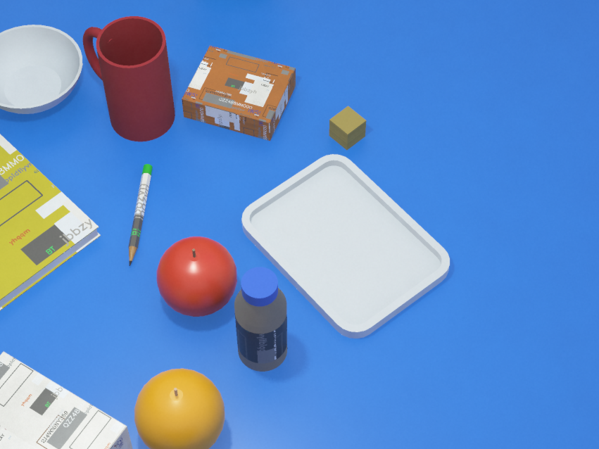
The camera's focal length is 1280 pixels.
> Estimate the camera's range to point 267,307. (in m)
1.049 meters
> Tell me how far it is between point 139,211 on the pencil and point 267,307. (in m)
0.218 meters
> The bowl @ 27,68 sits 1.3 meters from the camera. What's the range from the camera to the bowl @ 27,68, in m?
1.3 meters
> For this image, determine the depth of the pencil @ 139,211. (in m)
1.194 meters
